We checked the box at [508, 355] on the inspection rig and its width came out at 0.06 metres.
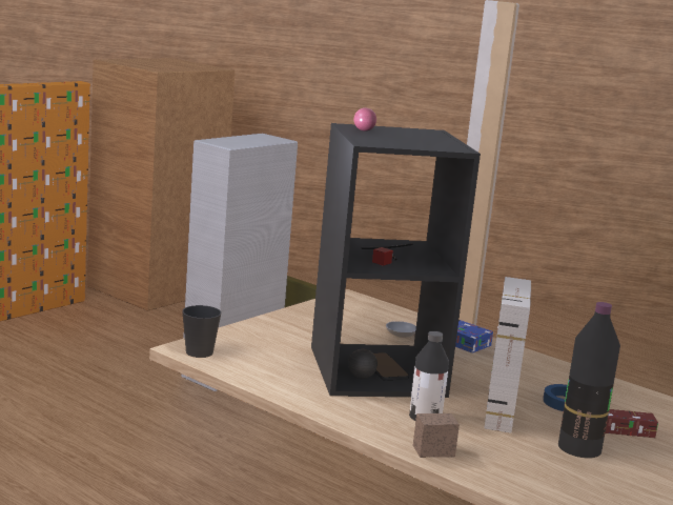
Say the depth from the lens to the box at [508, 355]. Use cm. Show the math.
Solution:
Physical size ≈ 6.0 cm (as stated)
Opposite edges: (494, 352), (522, 357)
Size in pixels = sqrt((522 - 494)^2 + (357 - 352)^2) = 28 px
Focal length ≈ 1030 px
Distance = focal length * physical size / size in pixels = 1030 * 6.0 / 28 = 220.7 cm
